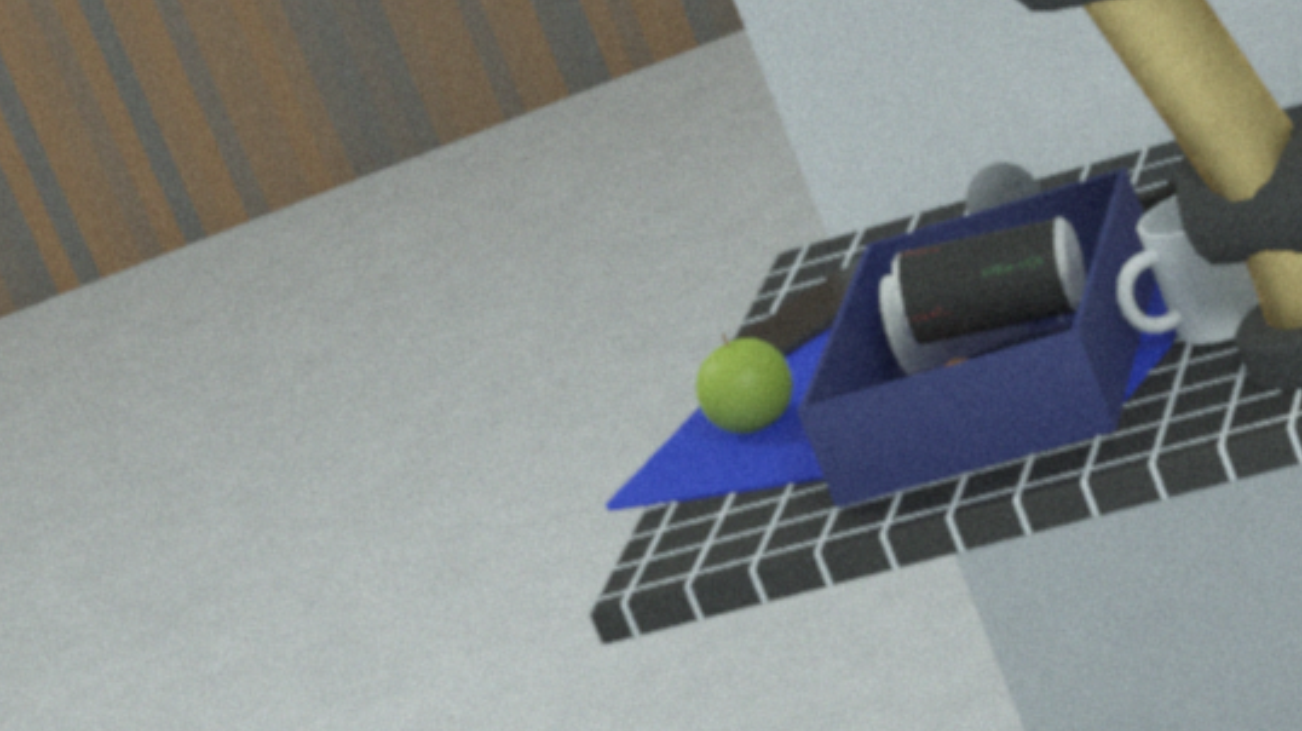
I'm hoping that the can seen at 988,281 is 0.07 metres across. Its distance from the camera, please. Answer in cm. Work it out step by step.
Actual span: about 6.5 cm
Endpoints: (979, 234), (999, 327)
Span in the image = sqrt((999 - 979)^2 + (327 - 234)^2) = 95 px
Focal length: about 4950 px
Distance from the camera = focal length * actual span / span in the image = 4950 * 6.5 / 95 = 338.7 cm
